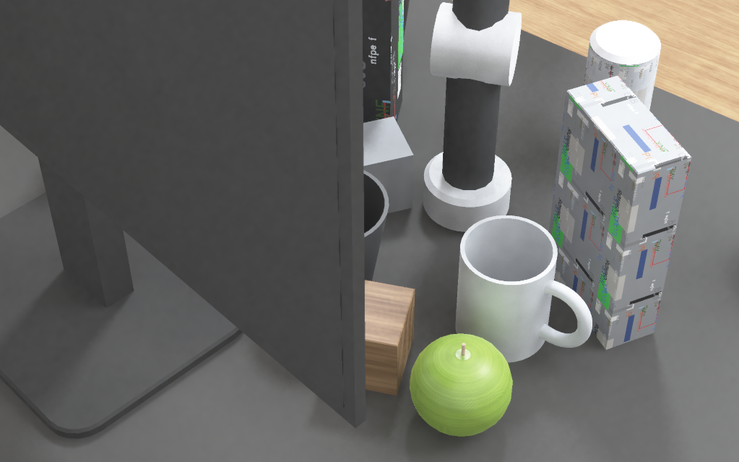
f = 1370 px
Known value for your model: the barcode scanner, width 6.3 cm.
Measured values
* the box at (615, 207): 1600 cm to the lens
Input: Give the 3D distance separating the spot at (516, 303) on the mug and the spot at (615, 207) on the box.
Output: ~9.5 cm
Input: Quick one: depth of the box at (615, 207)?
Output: It looks closer to 91.2 cm, so I'd double-check that 1600 cm.
